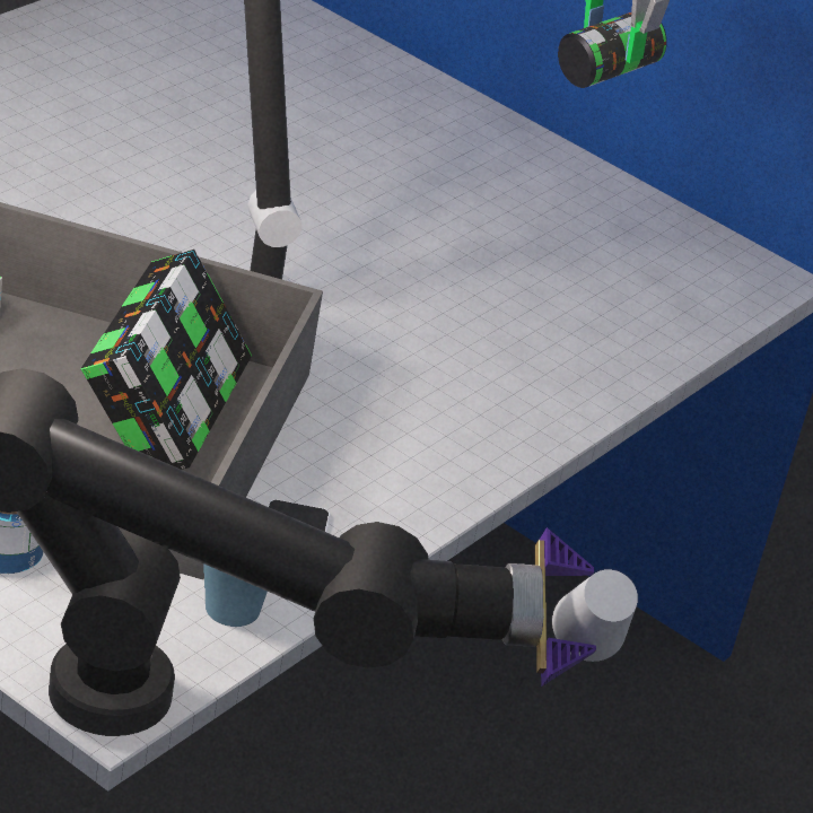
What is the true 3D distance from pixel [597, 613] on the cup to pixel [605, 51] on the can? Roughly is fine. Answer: 88 cm
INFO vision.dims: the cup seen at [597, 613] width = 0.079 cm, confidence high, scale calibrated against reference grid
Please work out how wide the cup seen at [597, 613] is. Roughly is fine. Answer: I think there's been a mix-up: it looks like 6 cm, not 0.079 cm.
